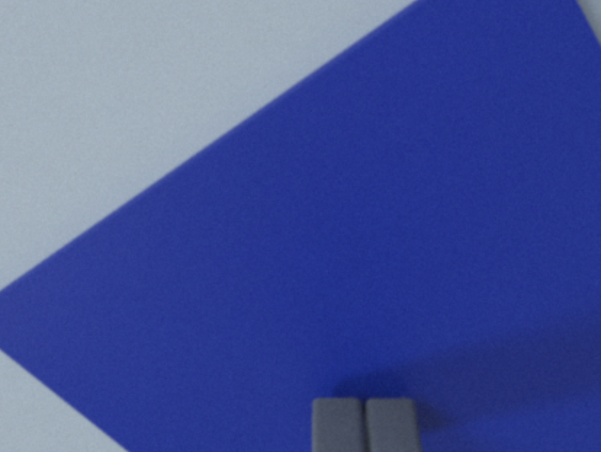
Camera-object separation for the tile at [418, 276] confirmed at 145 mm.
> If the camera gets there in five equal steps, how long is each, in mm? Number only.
29
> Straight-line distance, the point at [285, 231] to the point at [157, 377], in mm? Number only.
51
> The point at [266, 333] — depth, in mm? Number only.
156
